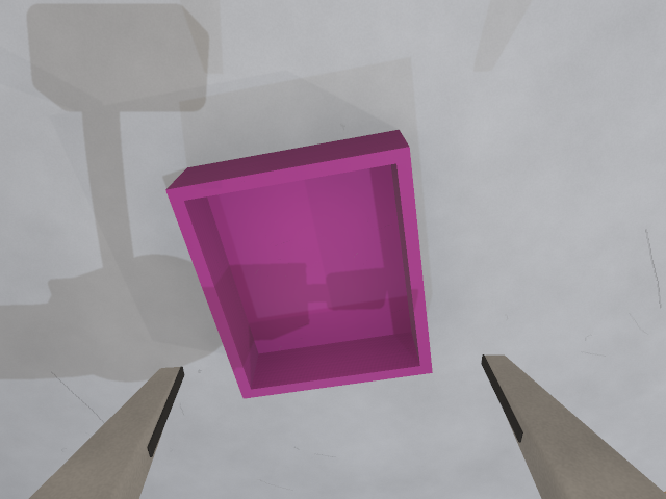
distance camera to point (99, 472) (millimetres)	117
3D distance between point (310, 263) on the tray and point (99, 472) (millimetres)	149
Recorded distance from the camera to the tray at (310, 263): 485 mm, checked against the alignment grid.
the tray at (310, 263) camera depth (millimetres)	485
